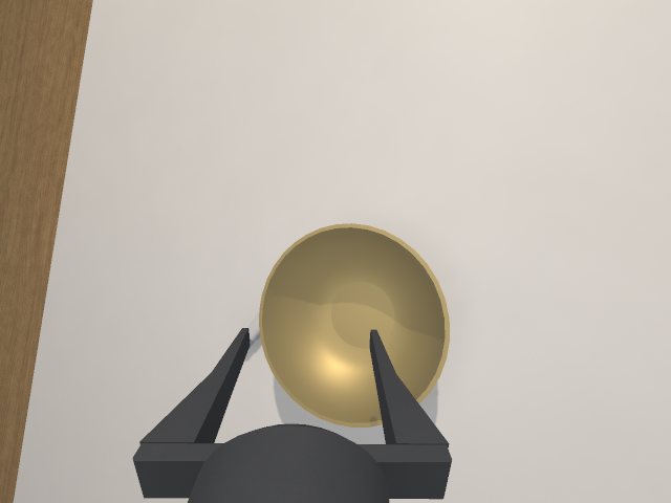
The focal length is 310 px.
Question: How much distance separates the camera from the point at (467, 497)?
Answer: 234 millimeters

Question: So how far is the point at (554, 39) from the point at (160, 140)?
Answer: 404 millimeters

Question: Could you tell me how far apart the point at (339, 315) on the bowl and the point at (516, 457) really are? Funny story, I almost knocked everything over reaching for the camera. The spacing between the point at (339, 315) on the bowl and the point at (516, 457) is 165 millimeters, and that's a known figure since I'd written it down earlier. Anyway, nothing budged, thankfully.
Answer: 165 millimeters

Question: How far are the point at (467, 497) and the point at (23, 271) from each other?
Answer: 2815 millimeters

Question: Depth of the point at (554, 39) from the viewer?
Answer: 235 millimeters

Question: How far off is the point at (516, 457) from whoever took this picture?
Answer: 224 millimeters

